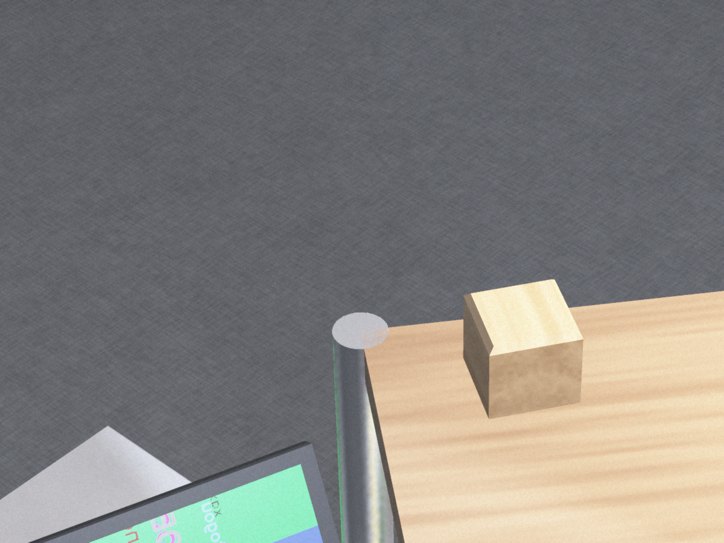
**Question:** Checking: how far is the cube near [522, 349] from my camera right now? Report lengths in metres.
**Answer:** ~0.539 metres

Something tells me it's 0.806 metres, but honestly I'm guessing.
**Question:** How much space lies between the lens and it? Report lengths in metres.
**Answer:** ~0.539 metres

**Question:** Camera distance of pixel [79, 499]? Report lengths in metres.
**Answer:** ~1.414 metres

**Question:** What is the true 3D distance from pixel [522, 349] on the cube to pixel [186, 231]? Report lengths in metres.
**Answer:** ~2.163 metres

